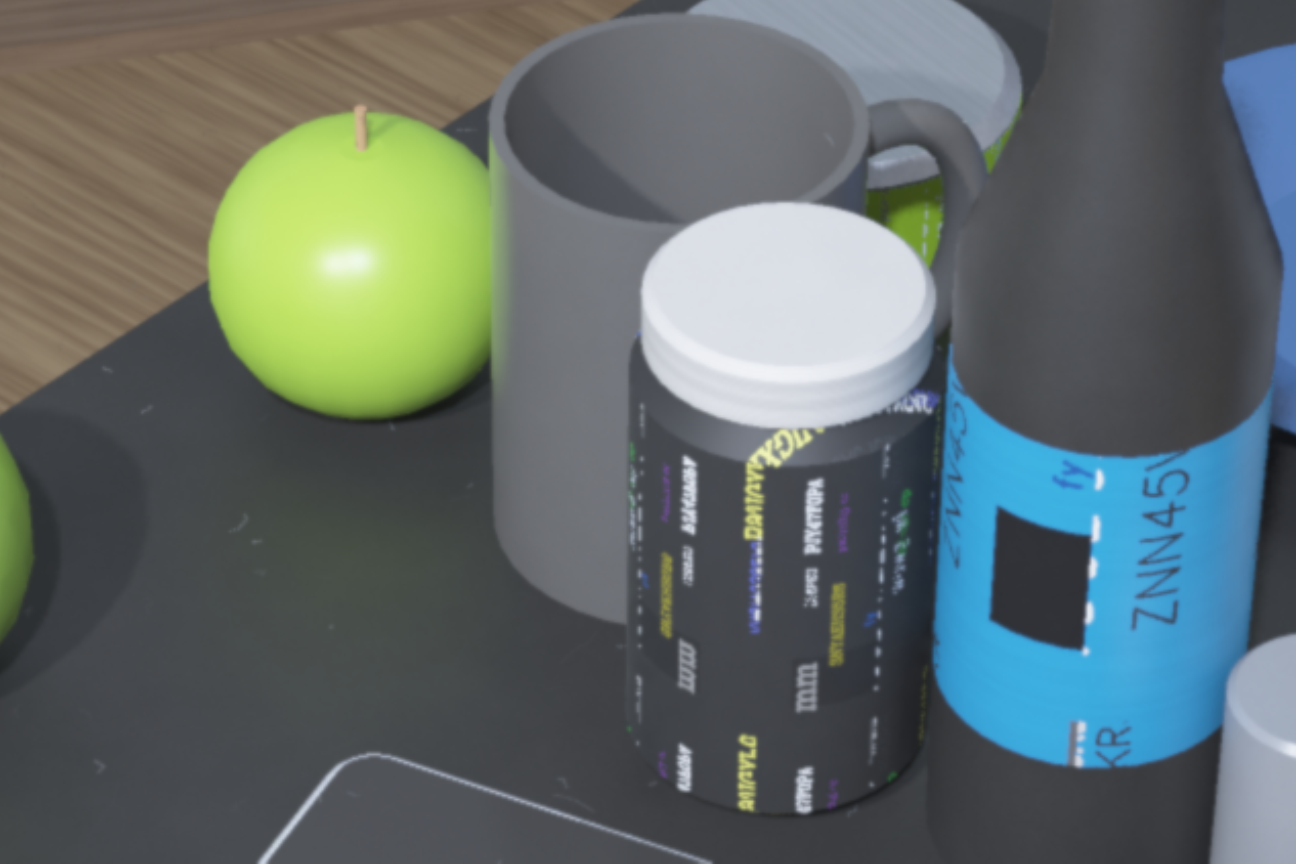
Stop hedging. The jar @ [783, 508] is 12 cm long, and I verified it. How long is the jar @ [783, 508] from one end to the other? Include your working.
True span = 12.0 cm (from the question)
Answer: 12.0 cm
